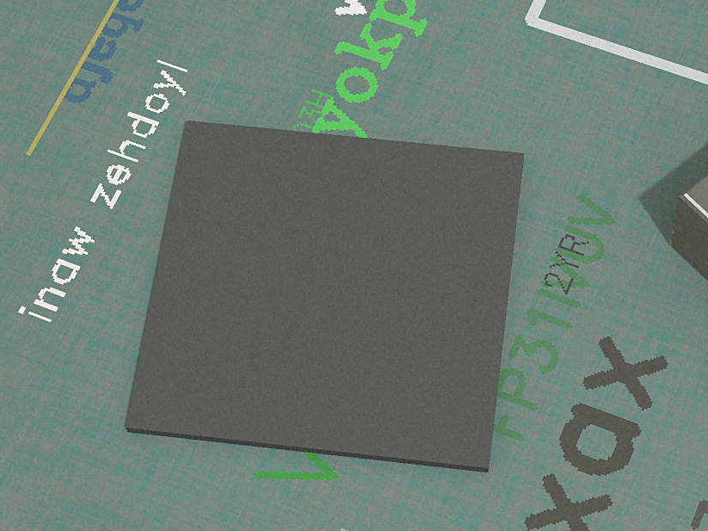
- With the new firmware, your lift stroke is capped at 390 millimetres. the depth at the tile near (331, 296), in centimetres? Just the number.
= 58.9
